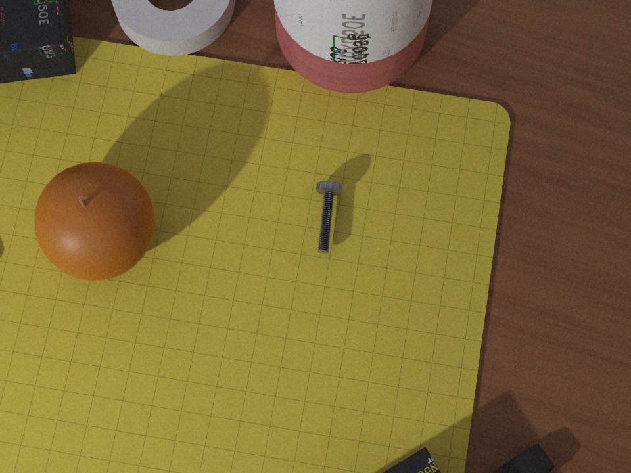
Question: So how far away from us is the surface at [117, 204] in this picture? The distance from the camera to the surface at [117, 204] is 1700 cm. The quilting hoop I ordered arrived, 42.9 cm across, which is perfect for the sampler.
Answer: About 58.3 cm, going by the photo. Is 1700 cm a typo?

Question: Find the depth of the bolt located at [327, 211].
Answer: Approximately 63 cm

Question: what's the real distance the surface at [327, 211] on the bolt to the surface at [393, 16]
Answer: Approximately 11.5 cm

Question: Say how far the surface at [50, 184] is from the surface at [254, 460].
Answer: Approximately 17.8 cm

